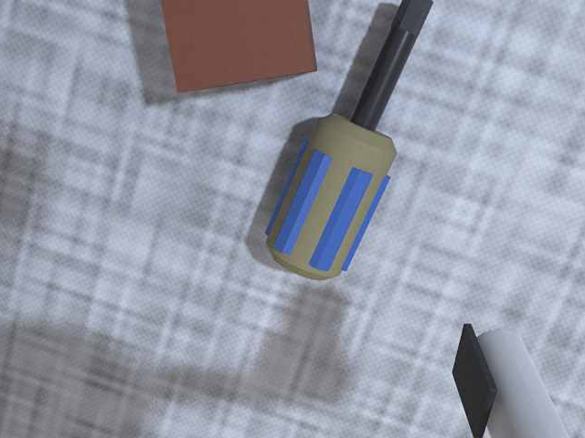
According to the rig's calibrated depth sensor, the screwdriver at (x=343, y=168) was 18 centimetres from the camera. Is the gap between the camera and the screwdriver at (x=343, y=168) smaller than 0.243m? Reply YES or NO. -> YES
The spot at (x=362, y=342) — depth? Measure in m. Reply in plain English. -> 0.221m.
